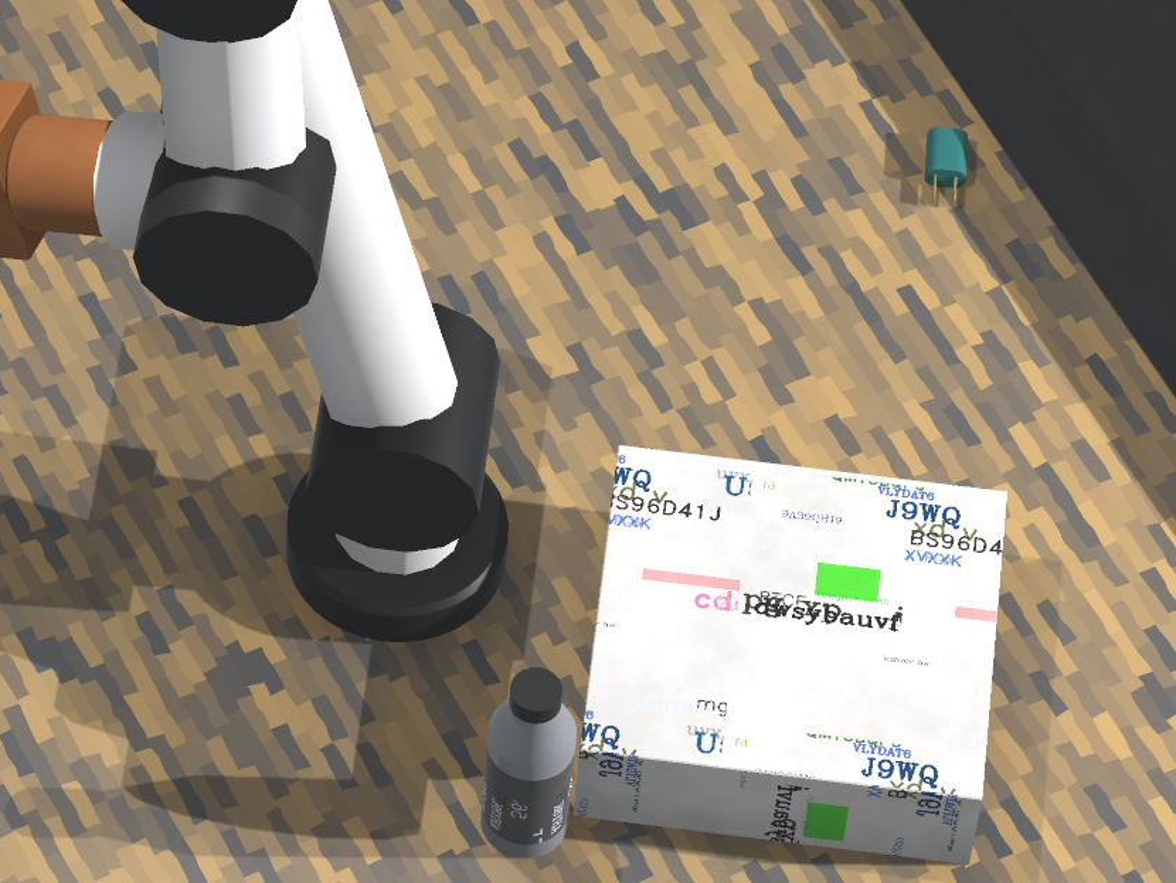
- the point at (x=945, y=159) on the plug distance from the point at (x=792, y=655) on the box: 43 centimetres
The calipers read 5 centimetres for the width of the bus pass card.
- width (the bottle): 5 centimetres
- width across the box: 23 centimetres
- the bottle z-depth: 367 centimetres
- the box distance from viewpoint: 375 centimetres
